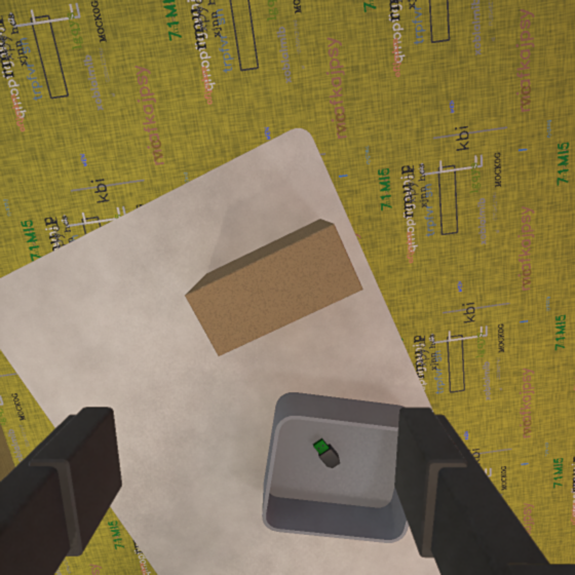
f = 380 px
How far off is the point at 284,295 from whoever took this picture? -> 278 millimeters.
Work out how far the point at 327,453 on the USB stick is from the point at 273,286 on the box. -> 213 millimeters.
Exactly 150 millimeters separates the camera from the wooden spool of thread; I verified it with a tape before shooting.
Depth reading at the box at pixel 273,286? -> 276 millimeters.
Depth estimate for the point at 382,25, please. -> 322 millimeters.
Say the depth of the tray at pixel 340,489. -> 415 millimeters.
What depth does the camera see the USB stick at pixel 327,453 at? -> 393 millimeters.
